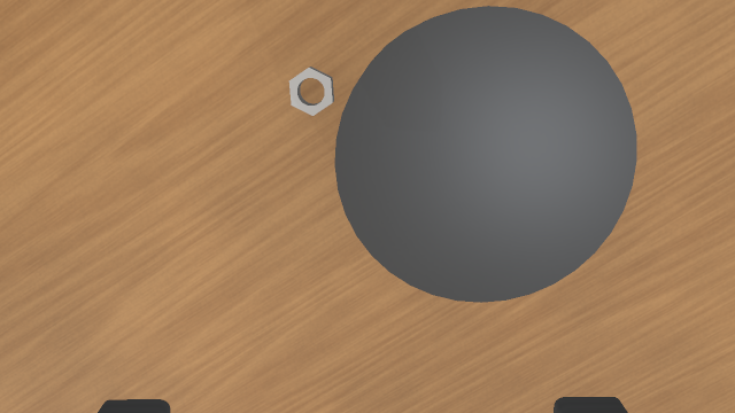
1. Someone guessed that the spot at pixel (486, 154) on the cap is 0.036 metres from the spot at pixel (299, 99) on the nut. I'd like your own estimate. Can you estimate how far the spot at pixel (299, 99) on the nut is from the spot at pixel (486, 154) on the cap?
They're about 0.047 metres apart.
